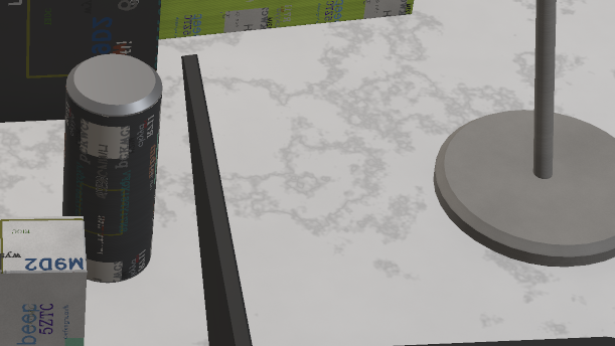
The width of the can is 0.052m.
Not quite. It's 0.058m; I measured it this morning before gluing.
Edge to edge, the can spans 0.058m.
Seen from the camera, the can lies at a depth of 1.247m.
